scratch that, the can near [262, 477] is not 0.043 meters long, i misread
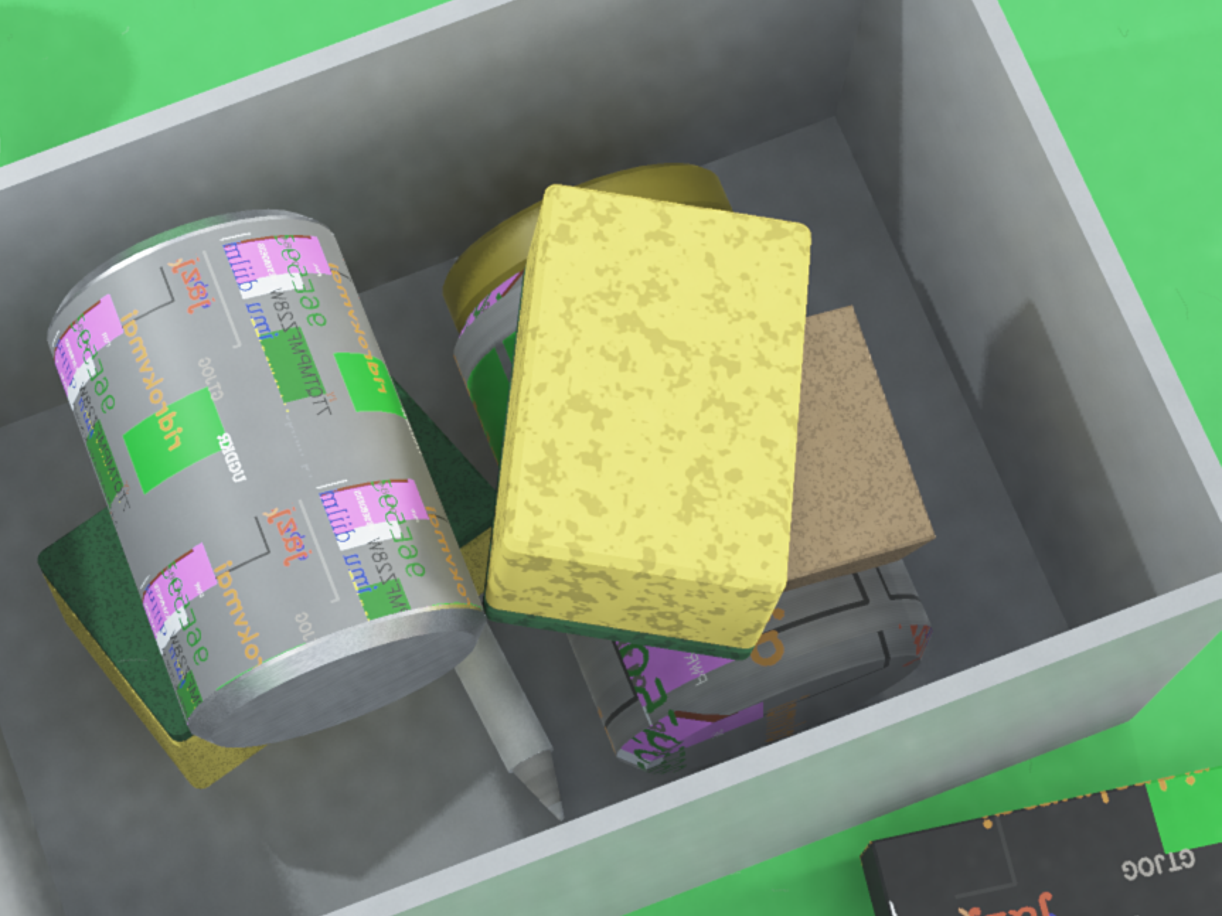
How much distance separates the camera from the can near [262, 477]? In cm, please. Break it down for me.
True size ~ 12.5 cm
Edges: (171, 229), (354, 717)
Apparent size = sqrt((354 - 171)**2 + (717 - 229)**2) = 521 px
Focal length ~ 3080 px
Depth = focal length * true size / apparent size = 3080 * 12.5 / 521 = 73.9 cm
